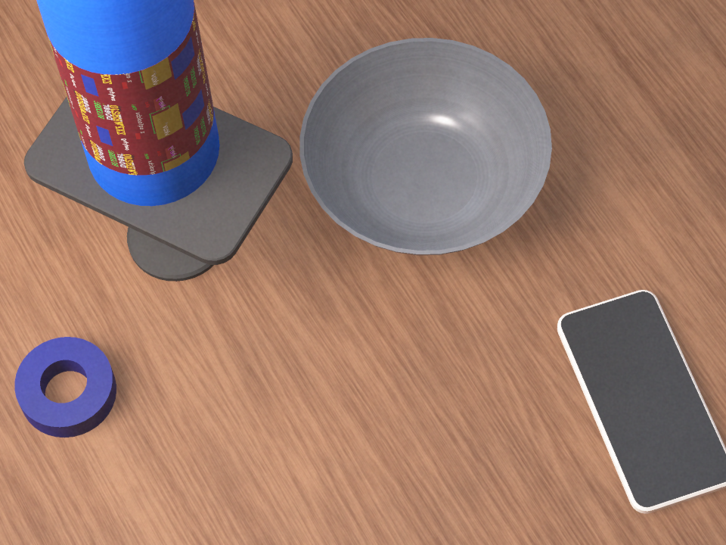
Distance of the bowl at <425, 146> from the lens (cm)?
131.4
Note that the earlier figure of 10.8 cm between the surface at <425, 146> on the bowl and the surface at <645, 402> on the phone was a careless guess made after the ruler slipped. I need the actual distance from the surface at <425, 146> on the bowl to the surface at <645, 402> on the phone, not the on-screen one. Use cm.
25.2
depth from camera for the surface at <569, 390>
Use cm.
122.8
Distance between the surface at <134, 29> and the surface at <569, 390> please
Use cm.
41.3
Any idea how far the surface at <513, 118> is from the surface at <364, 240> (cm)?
15.5
